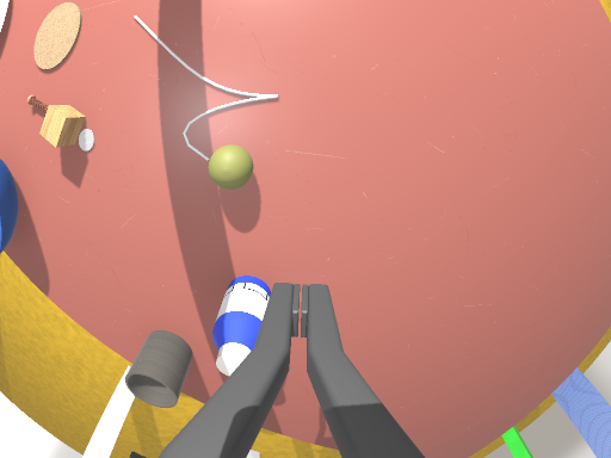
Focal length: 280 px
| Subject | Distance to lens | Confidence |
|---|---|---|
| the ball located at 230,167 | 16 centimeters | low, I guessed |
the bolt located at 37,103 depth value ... 20 centimeters
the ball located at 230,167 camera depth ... 21 centimeters
